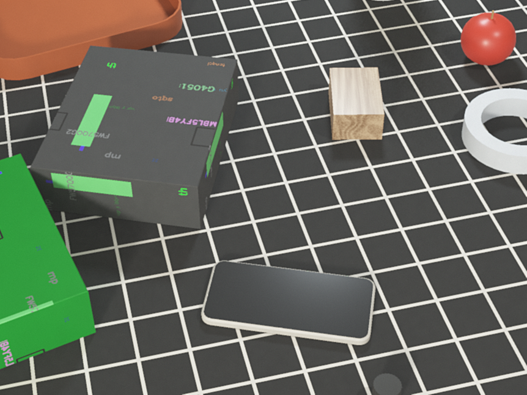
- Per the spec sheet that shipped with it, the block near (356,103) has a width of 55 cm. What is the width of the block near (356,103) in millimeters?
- 55 cm can't be right. It looks like about 55 millimeters.
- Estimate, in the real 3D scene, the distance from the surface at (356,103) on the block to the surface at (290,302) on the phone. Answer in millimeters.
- That's roughly 259 millimeters.
